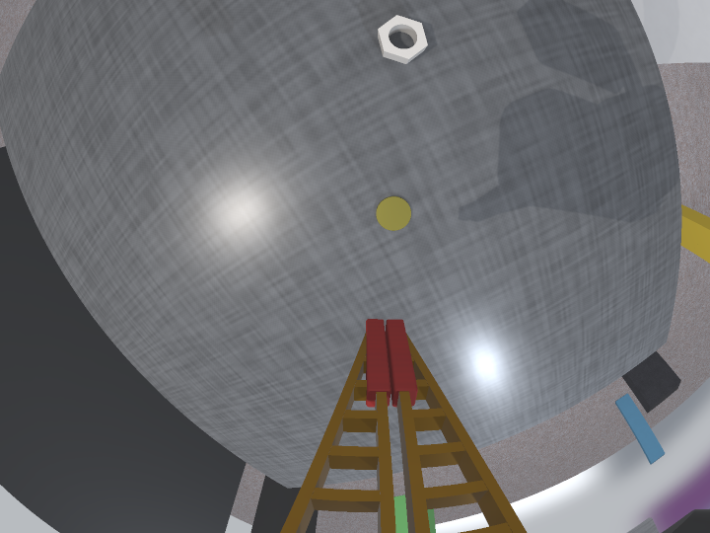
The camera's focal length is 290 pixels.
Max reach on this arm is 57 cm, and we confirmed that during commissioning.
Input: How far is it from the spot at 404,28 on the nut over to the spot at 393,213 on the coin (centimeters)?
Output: approximately 11.9 centimetres
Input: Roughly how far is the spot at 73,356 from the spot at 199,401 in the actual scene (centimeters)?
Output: approximately 25.6 centimetres
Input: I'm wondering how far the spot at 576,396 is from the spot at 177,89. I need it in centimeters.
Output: approximately 51.1 centimetres
